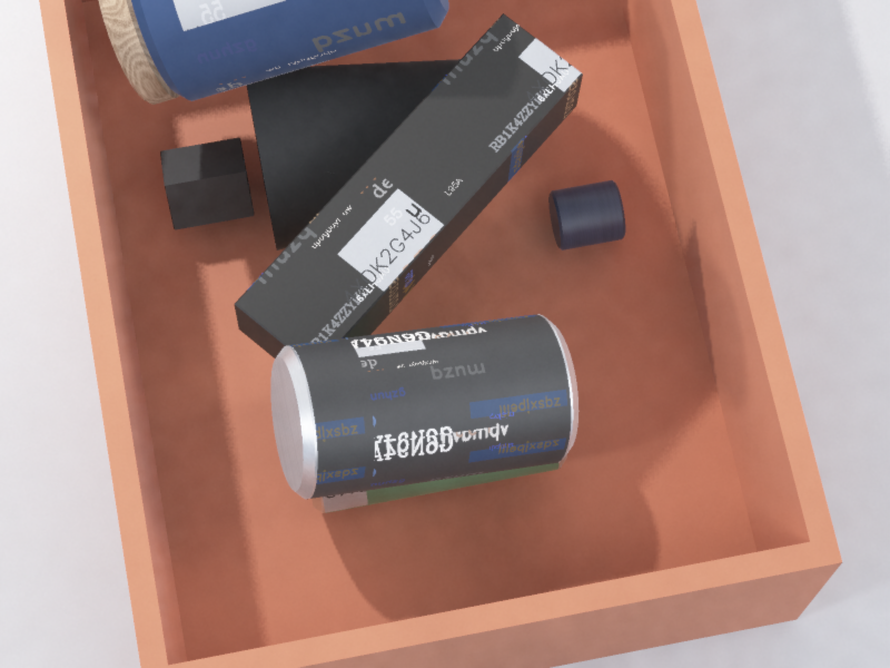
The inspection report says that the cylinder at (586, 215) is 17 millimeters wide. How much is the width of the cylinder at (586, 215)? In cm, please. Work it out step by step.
Actual size = 1.7 cm, as given
Answer: 1.7 cm
